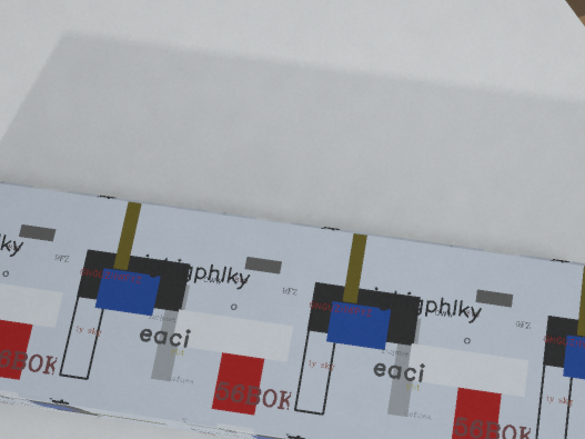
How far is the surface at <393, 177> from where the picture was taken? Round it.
About 0.26 meters.
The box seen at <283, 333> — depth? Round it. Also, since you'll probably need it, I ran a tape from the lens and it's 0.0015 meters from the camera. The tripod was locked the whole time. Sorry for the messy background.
About 0.21 meters, going by the photo. Is 0.0015 meters a typo?
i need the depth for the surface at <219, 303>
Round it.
About 0.21 meters.
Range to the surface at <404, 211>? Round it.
About 0.25 meters.
